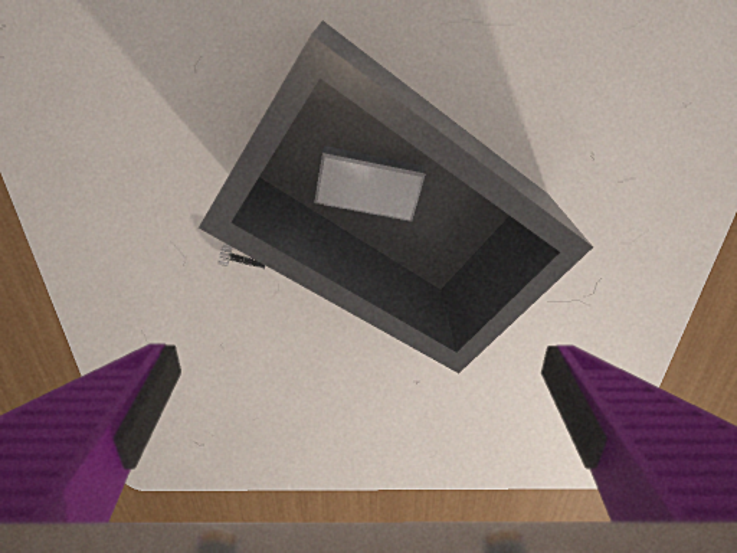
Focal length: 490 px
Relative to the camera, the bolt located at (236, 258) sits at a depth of 21.8 cm.
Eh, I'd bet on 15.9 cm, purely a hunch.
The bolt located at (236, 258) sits 21.8 cm from the camera.
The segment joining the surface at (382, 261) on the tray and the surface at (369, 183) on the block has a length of 3.8 cm.
